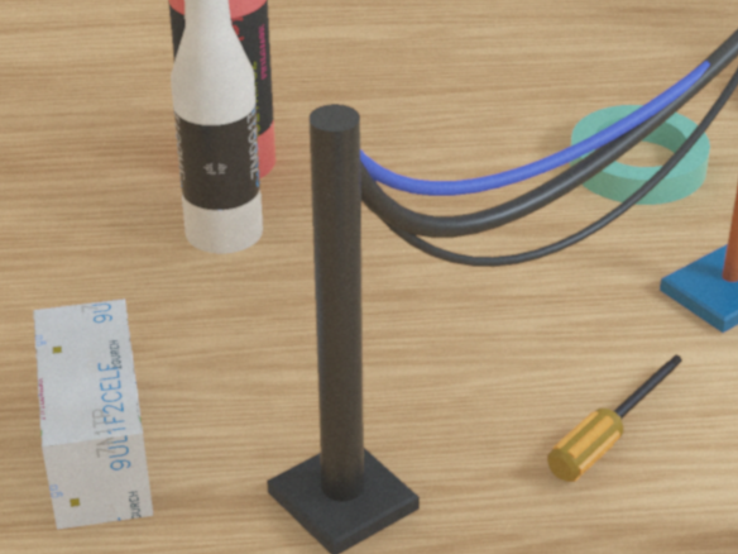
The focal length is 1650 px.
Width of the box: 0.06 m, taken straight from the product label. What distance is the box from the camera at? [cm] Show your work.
Physical size ~ 6.0 cm (given)
Opposite edges: (41, 420), (137, 407)
Size in the image = sqrt((137 - 41)**2 + (420 - 407)**2) = 97 px
Distance = focal length * physical size / size in the image = 1650 * 6.0 / 97 = 102.1 cm
